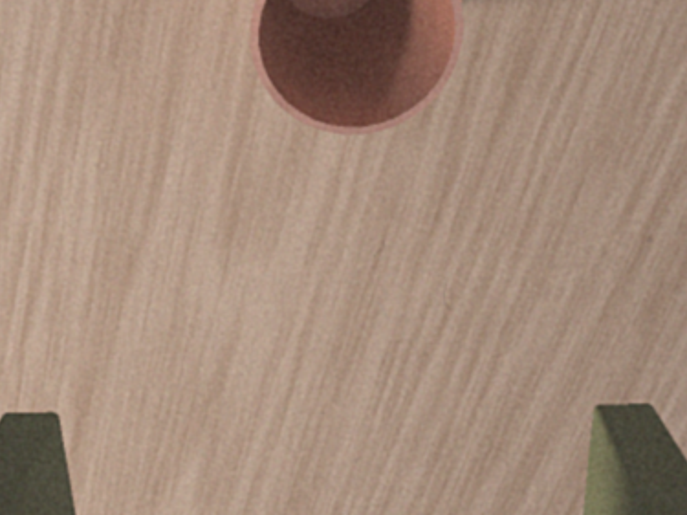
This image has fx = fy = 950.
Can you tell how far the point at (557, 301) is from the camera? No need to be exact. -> 53 centimeters.
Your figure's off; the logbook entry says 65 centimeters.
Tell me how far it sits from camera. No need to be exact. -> 65 centimeters.
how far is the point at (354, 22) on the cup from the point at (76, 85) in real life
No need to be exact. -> 16 centimeters.
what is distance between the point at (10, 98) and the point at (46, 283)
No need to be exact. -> 13 centimeters.
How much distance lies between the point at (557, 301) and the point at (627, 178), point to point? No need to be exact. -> 10 centimeters.
